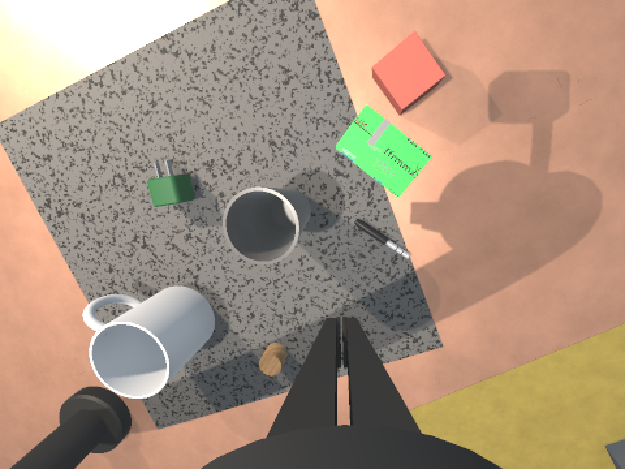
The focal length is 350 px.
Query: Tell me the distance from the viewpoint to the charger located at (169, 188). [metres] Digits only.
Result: 0.368
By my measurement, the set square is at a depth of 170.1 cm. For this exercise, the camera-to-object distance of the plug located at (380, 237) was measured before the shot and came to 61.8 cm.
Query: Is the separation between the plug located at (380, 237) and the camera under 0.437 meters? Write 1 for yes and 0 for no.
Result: 0
